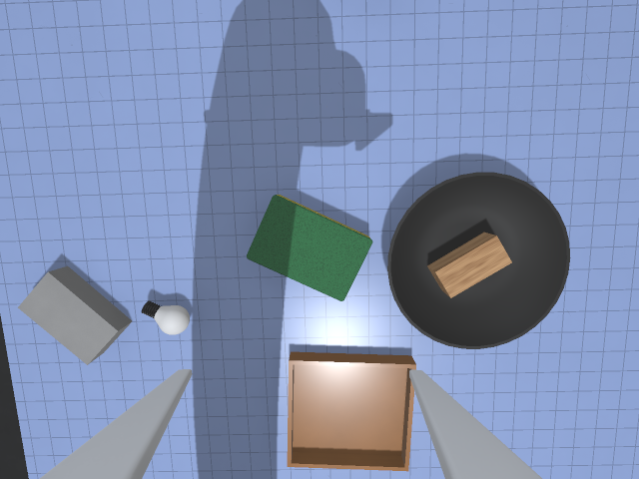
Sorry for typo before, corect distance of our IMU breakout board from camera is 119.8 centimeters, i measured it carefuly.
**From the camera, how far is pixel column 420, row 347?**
approximately 36.2 centimeters

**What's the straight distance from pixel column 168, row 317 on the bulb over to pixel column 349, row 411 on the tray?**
approximately 21.3 centimeters

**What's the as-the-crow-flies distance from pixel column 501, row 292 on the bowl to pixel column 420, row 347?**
approximately 9.8 centimeters

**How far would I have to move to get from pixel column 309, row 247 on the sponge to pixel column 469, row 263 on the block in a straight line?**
approximately 14.9 centimeters

